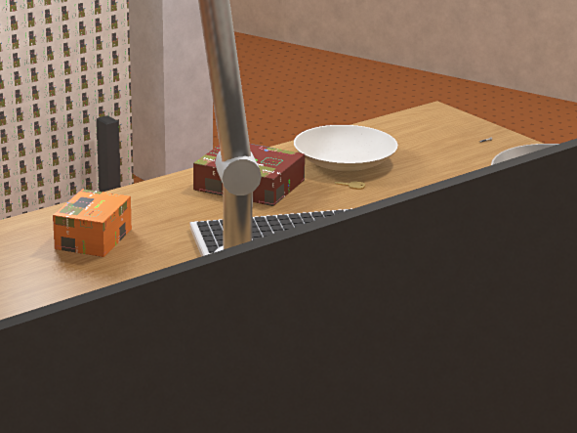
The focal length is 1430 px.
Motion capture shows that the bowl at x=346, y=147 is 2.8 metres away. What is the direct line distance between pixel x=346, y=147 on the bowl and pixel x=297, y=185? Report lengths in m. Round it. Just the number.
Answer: 0.2
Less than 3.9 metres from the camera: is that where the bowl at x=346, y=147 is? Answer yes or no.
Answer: Yes
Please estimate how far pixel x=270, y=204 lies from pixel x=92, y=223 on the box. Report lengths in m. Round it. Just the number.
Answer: 0.4
